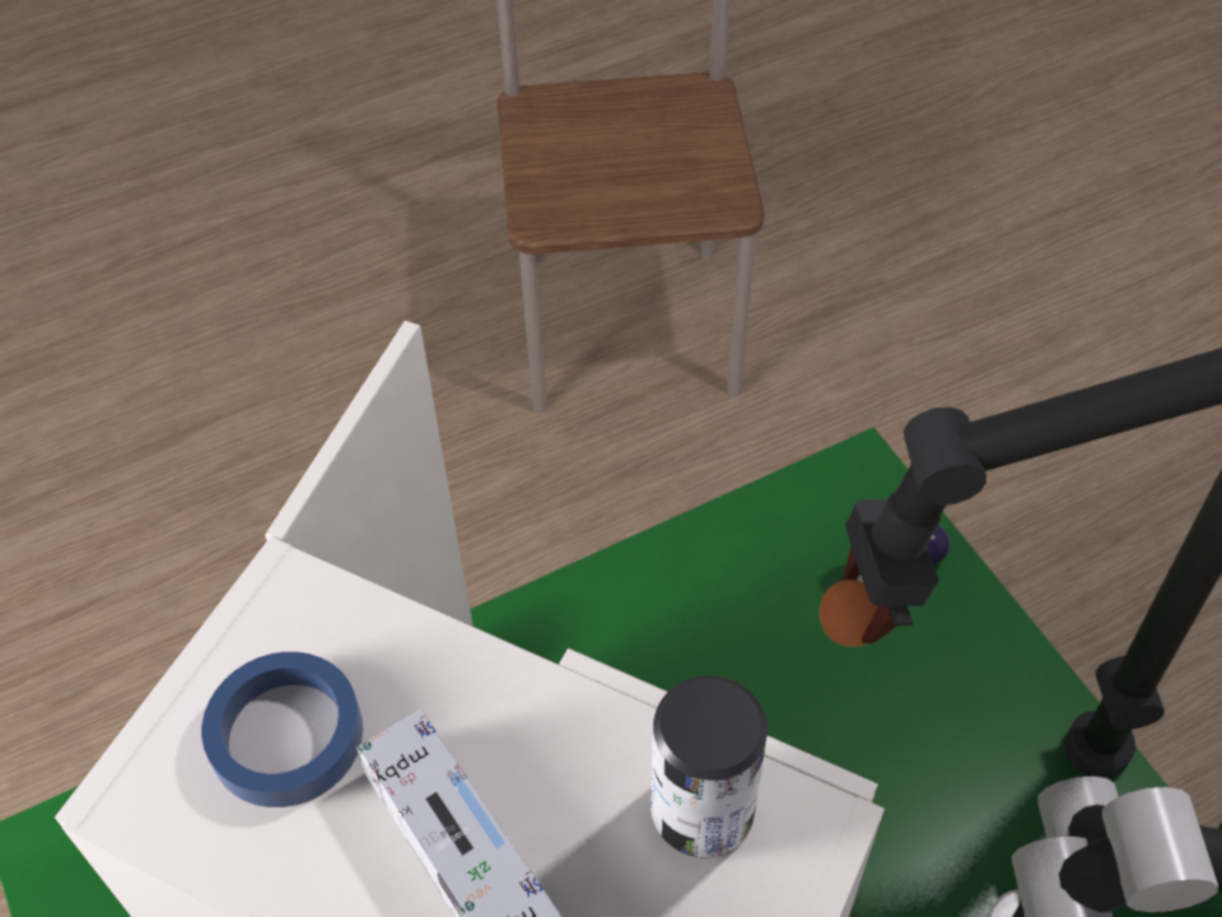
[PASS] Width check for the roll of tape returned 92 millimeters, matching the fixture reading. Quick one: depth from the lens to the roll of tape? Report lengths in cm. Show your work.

Physical size ≈ 9.2 cm (as stated)
Edges: (211, 765), (354, 693)
Apparent size = √((354 − 211)² + (765 − 693)²) = 160 px
Focal length ≈ 1460 px
Distance = focal length × physical size ÷ apparent size = 1460 × 9.2 ÷ 160 = 83.9 cm
